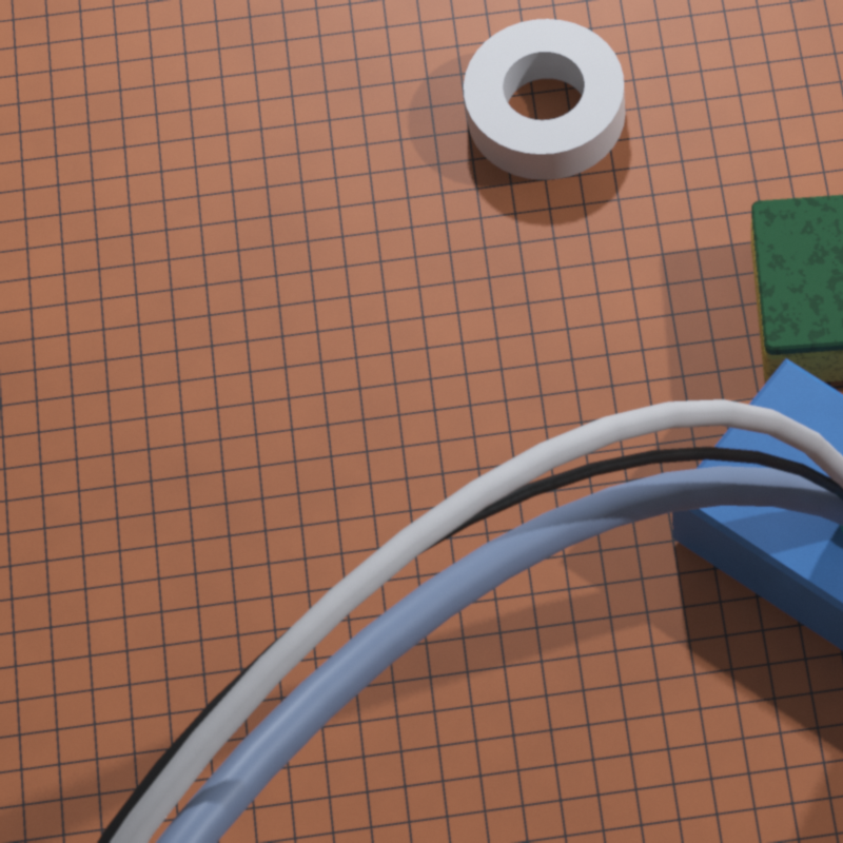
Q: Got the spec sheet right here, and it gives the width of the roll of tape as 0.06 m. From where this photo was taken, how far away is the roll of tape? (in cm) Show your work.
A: True span ≈ 6.0 cm (your figure)
Opposite edges: (465, 104), (623, 94)
Span in pixels = √((623 - 465)² + (104 - 94)²) = 158 px
Focal length ≈ 3260 px
Depth = focal length × true span / span in pixels = 3260 × 6.0 / 158 = 123.8 cm
